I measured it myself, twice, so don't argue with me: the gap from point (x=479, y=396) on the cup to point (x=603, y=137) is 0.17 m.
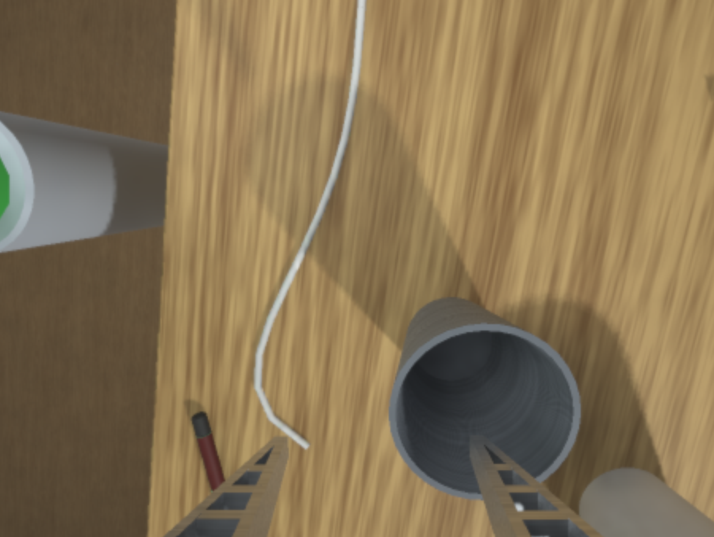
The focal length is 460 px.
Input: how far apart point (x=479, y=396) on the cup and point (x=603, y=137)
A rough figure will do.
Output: 0.17 m
